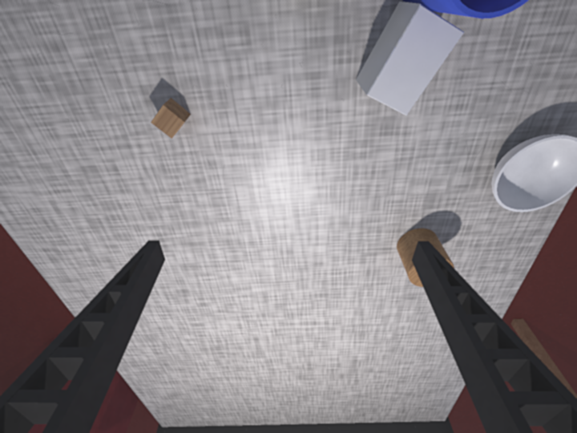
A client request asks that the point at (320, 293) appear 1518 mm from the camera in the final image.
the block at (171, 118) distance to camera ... 311 mm
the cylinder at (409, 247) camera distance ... 409 mm
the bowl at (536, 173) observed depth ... 368 mm
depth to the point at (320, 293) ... 506 mm
